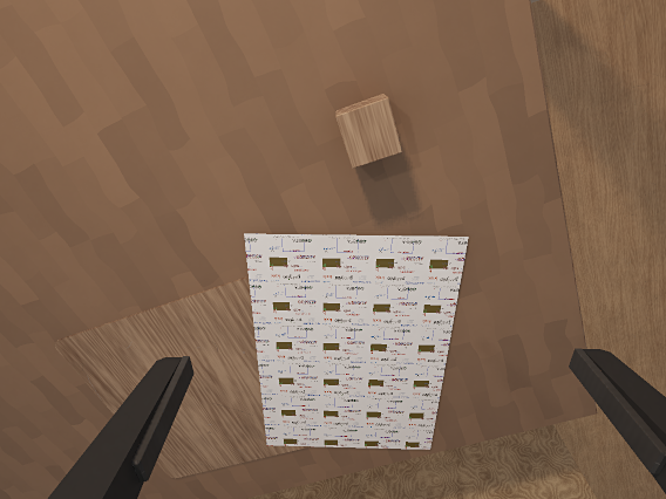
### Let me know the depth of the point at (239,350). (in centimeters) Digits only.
42.2

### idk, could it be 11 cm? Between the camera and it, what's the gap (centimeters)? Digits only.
42.2

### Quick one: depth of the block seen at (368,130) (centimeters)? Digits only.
28.3

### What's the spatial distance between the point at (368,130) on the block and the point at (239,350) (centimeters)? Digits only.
27.6

